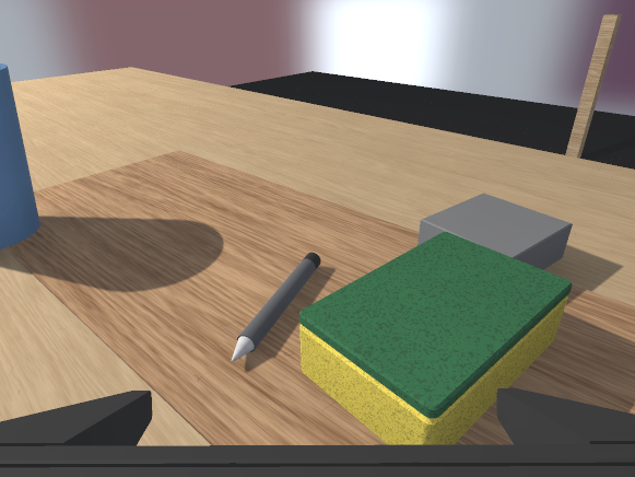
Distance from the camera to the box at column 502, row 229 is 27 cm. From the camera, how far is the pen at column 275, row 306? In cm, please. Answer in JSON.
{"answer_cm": 23.2}
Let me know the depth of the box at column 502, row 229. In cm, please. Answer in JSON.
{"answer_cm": 27}
